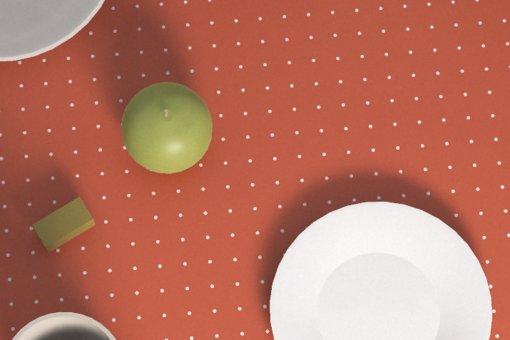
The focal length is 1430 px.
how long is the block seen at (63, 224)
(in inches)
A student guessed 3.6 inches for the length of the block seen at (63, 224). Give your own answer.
1.6
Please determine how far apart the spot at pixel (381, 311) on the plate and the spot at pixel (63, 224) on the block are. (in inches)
9.5
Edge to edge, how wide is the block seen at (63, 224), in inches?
0.9
